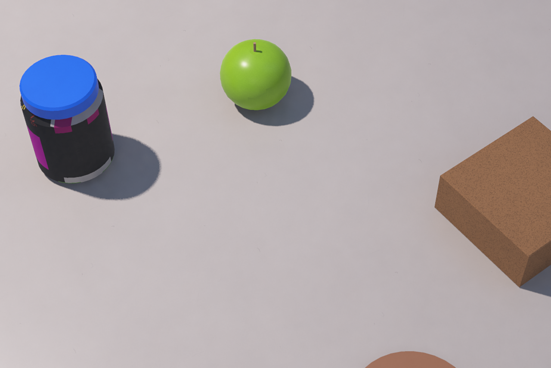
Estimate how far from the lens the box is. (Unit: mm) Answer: The camera is 886 mm from the box.
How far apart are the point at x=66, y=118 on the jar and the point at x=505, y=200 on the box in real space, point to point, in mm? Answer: Estimated: 377 mm.
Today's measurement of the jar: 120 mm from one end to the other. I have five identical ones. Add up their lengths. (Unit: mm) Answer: Going by the figure you gave, it's 600 mm.
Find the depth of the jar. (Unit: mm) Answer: The depth is 920 mm.
